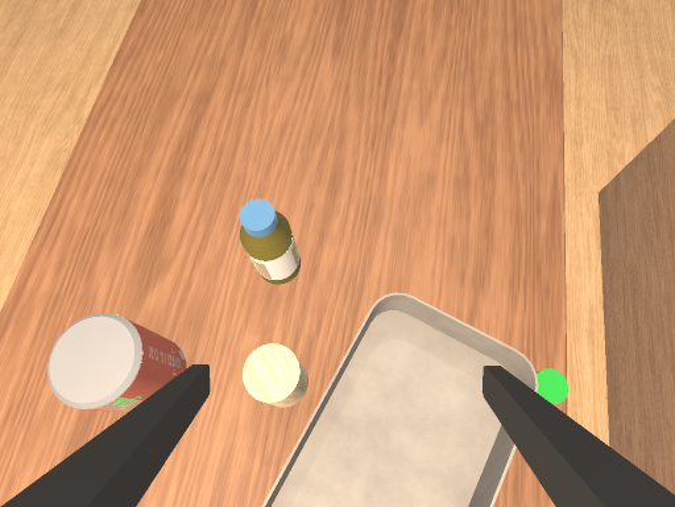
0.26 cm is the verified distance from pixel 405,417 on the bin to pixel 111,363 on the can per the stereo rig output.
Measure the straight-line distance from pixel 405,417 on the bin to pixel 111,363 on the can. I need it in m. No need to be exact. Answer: 0.26 cm can't be right. It looks like about 0.26 m.
